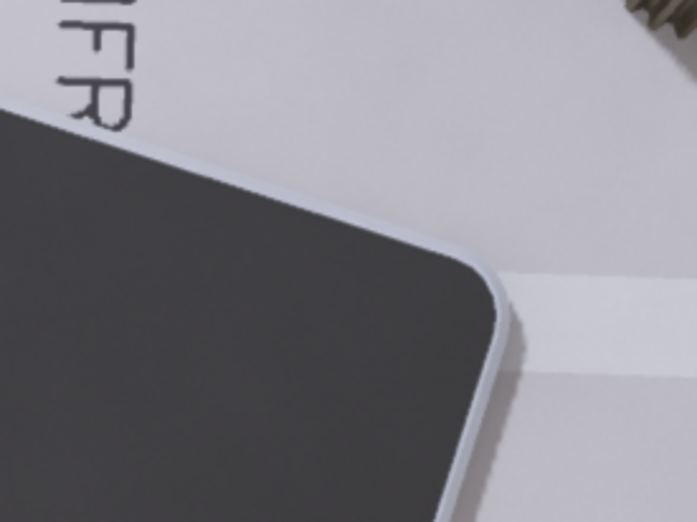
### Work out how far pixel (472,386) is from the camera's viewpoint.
26.2 cm

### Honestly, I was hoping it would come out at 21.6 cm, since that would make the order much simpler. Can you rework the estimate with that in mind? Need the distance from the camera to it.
26.2 cm

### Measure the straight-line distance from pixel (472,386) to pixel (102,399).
4.8 cm

